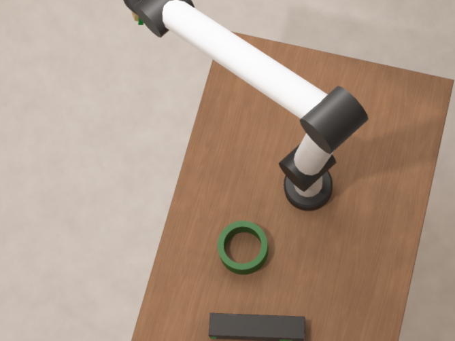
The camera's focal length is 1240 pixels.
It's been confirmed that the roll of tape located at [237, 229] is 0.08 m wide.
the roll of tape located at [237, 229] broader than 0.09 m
No.

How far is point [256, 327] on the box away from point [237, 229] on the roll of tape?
0.16 m.

